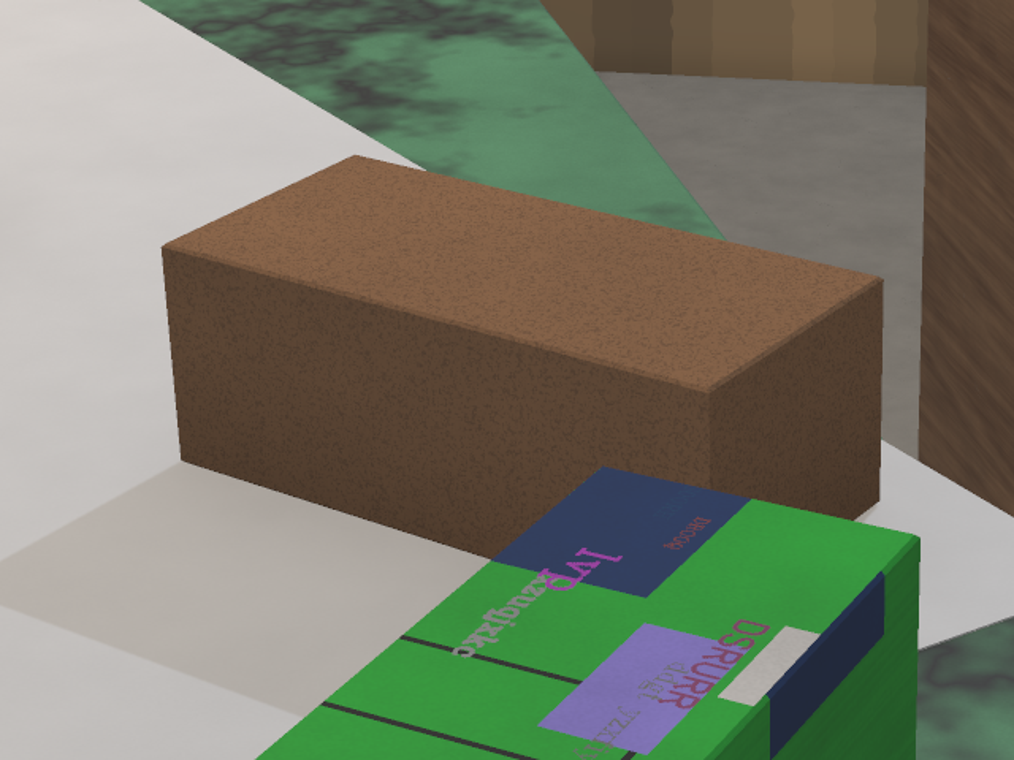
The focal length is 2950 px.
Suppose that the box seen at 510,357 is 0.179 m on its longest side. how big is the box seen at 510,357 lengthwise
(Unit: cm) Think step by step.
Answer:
Actual span = 17.9 cm (your figure)
So the length is 17.9 cm.
